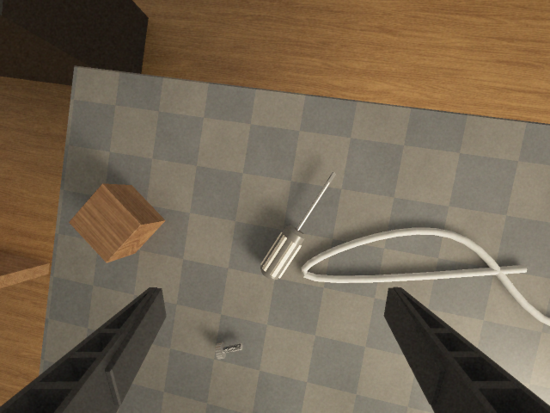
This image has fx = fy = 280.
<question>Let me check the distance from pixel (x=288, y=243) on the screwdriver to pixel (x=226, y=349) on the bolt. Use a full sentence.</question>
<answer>Pixel (x=288, y=243) on the screwdriver and pixel (x=226, y=349) on the bolt are 123 millimetres apart.</answer>
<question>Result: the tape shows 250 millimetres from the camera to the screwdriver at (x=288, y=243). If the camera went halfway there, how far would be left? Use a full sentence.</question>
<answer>That comes to 125 millimetres.</answer>
